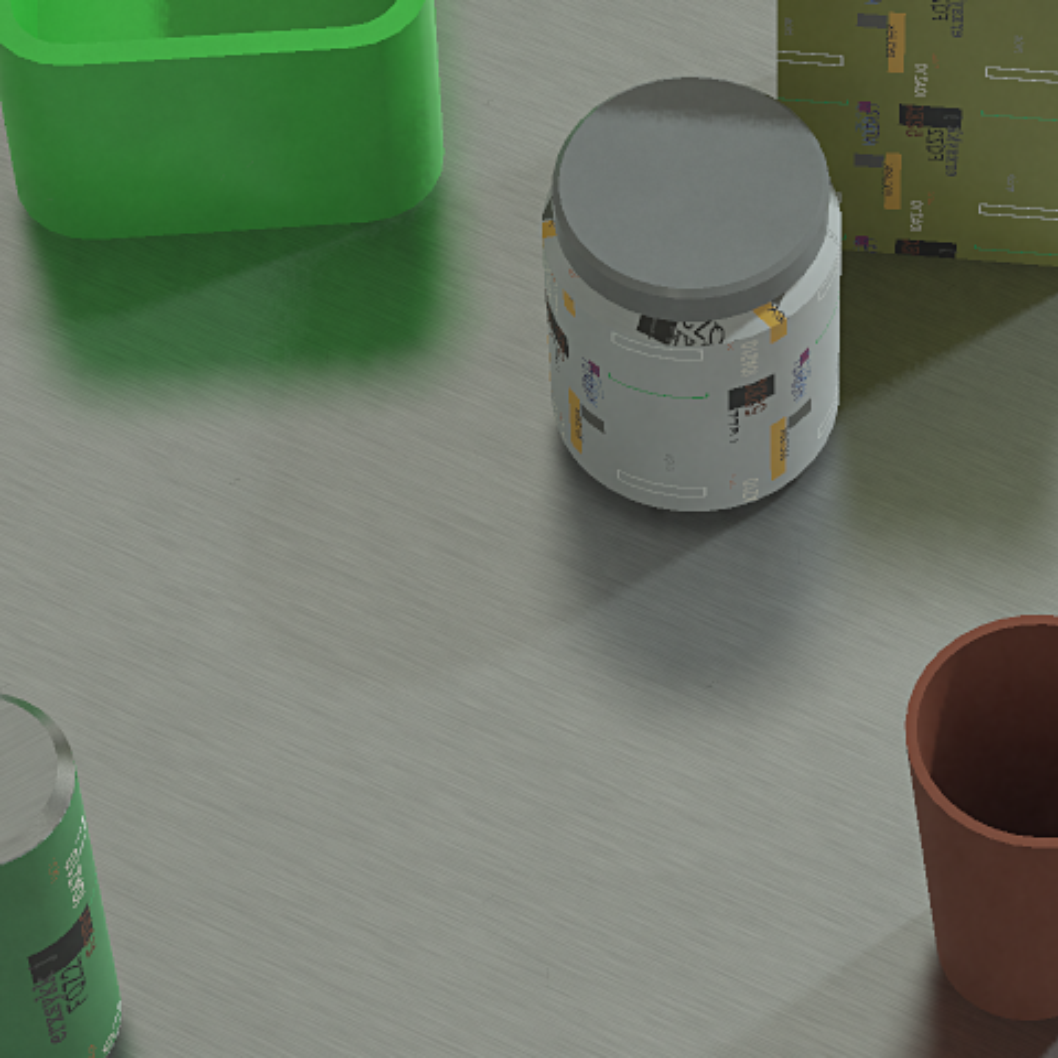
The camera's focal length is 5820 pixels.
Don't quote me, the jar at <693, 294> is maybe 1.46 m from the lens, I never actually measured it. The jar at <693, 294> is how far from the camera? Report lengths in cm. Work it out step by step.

Real span ≈ 8.3 cm
Edge pixels: (545, 294), (838, 294)
Span in pixels = 838 - 545 = 293 px
Distance = focal length · real span / span in pixels = 5820 · 8.3 / 293 = 164.9 cm
